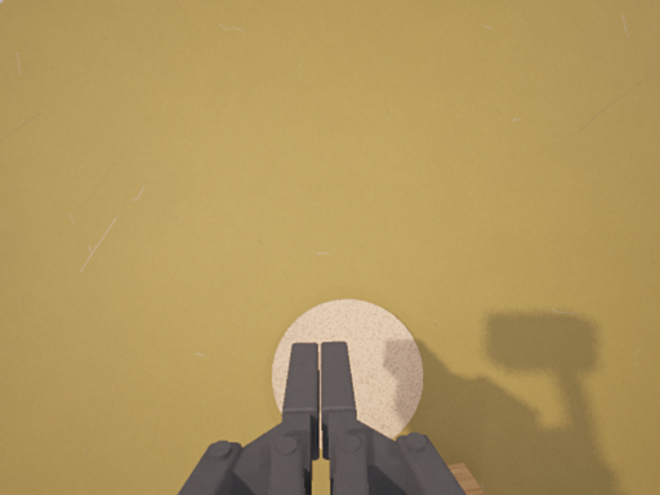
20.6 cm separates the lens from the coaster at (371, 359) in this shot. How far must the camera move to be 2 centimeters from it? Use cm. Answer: 18.6 centimeters
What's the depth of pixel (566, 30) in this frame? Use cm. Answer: 22.2 centimeters
